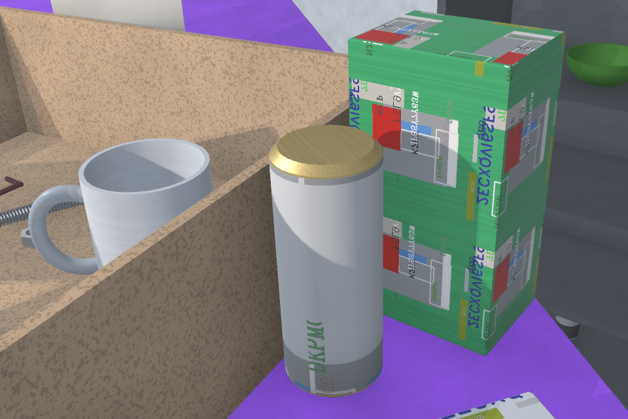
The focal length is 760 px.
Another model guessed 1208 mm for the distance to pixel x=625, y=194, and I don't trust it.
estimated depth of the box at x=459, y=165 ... 378 mm
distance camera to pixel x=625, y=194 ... 1436 mm
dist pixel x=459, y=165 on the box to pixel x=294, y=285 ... 101 mm
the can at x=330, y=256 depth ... 350 mm
